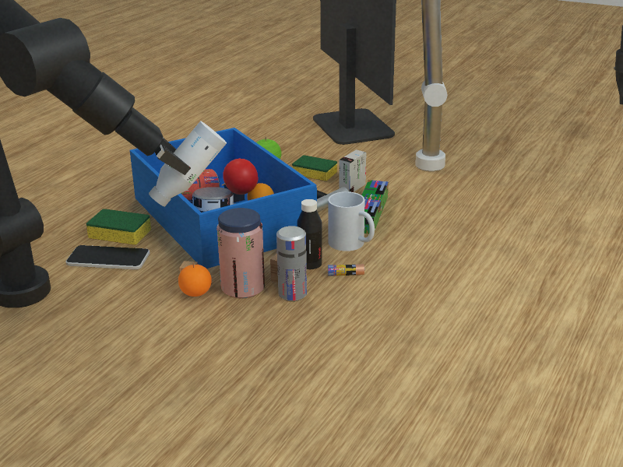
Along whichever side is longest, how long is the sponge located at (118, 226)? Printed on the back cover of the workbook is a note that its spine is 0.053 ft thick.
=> 0.4 ft
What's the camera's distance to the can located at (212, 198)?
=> 6 ft
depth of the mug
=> 5.8 ft
